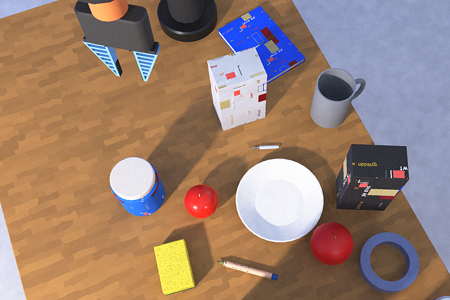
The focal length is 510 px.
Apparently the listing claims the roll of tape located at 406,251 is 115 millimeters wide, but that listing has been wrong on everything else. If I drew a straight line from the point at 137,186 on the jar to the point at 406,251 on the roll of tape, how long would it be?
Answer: about 517 millimeters
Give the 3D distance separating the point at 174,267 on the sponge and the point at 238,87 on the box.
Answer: about 352 millimeters
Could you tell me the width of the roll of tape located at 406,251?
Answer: about 111 millimeters
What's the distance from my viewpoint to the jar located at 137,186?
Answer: about 909 millimeters
